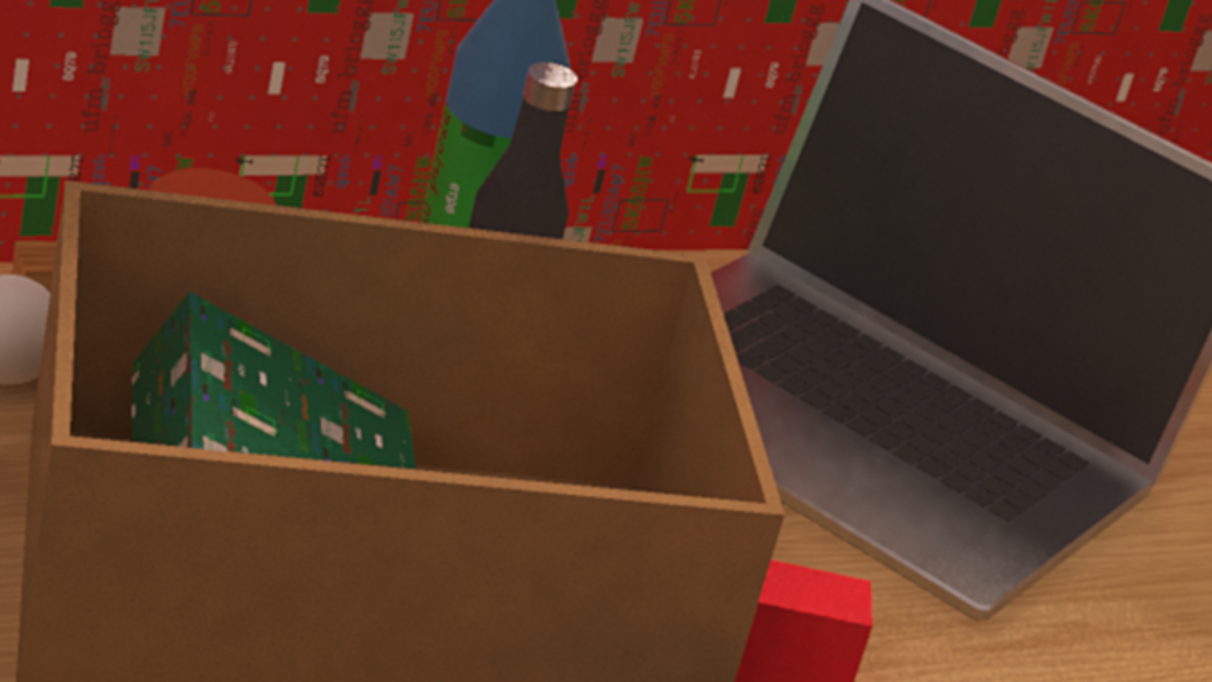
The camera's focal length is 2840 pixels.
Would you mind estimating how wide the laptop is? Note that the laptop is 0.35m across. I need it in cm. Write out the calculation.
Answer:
Real span = 35.0 cm (as stated)
So the width is 35.0 cm.
